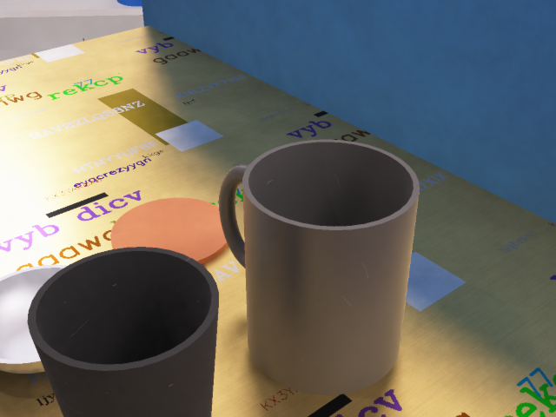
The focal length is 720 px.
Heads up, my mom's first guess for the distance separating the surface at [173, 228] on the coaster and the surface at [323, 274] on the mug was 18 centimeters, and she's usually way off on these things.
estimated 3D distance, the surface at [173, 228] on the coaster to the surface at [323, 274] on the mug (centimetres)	19.5
